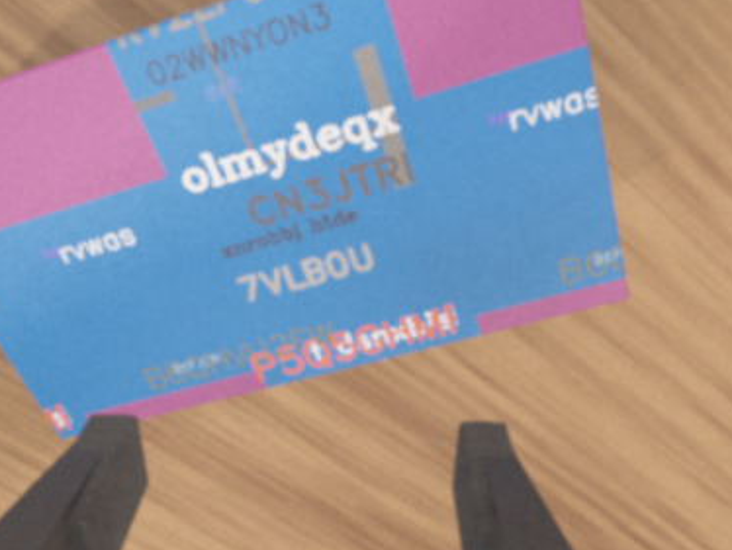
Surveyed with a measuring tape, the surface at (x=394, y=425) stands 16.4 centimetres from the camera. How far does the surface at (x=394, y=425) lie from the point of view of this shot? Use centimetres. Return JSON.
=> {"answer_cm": 16.4}
